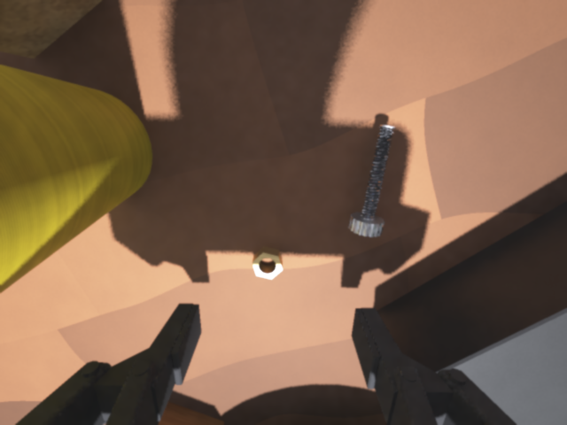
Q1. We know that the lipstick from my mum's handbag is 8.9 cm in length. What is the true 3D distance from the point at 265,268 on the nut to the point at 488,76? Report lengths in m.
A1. Around 0.123 m

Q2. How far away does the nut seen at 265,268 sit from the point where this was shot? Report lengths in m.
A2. Around 0.132 m

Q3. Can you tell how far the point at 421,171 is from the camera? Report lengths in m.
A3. Around 0.118 m

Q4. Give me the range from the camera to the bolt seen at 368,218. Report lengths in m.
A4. Around 0.115 m

